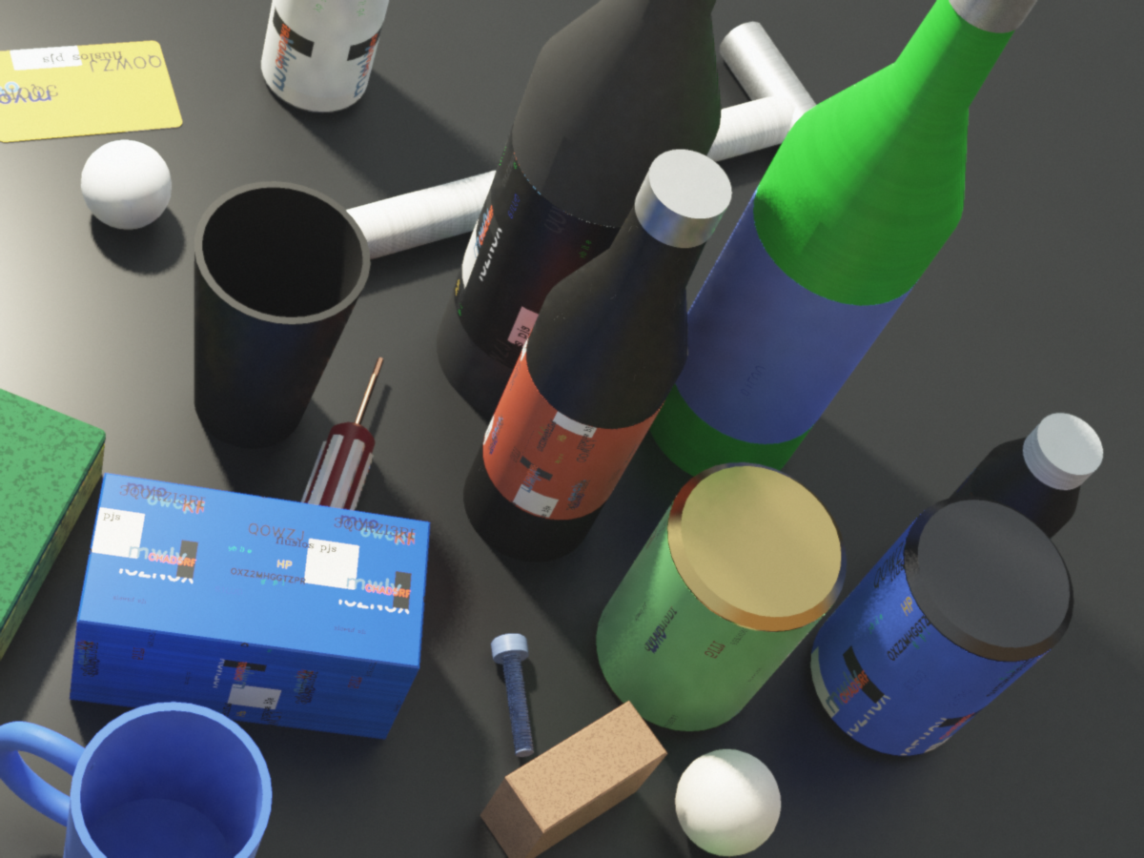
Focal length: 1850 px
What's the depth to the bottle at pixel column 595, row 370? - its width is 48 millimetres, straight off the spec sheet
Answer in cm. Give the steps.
Actual span ≈ 4.8 cm (from the question)
Endpoints: (535, 320), (671, 388)
Span in pixels = √((671 − 535)² + (388 − 320)²) = 152 px
Distance = focal length × actual span / span in pixels = 1850 × 4.8 / 152 = 58.4 cm
